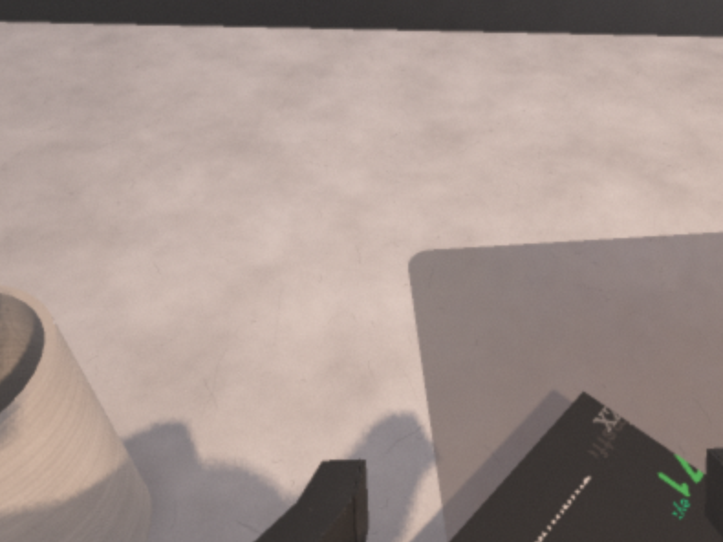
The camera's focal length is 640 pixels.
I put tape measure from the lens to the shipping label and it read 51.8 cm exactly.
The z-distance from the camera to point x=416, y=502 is 26.9 cm.
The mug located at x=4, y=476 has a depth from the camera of 19 cm.
